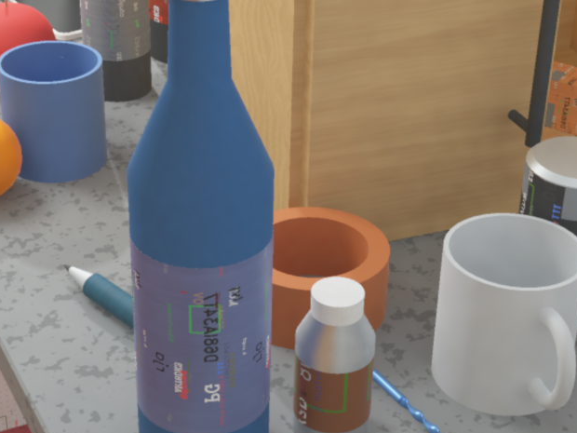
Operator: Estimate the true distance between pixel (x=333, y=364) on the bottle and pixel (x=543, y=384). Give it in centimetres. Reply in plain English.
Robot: Measured in 3D, the distance from pixel (x=333, y=364) on the bottle to pixel (x=543, y=384) is 14 centimetres.
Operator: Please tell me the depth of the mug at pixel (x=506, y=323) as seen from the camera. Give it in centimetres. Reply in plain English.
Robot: The camera sees the mug at pixel (x=506, y=323) at a depth of 76.5 centimetres.
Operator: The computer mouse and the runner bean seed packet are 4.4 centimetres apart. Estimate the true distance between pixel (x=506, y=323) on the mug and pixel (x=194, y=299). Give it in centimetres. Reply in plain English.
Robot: The direct distance between pixel (x=506, y=323) on the mug and pixel (x=194, y=299) works out to 20.1 centimetres.
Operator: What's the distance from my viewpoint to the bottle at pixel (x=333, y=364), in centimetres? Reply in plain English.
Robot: Seen from the camera, the bottle at pixel (x=333, y=364) lies at a depth of 73.3 centimetres.
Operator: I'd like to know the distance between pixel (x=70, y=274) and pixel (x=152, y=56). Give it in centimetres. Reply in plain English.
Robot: Measured in 3D, the distance from pixel (x=70, y=274) to pixel (x=152, y=56) is 38.7 centimetres.
